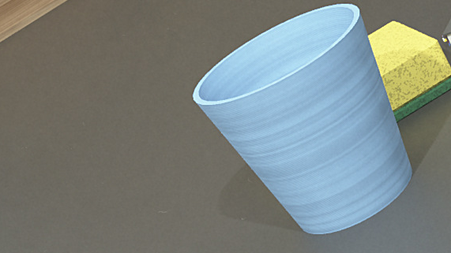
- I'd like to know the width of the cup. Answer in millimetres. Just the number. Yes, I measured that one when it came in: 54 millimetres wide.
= 54
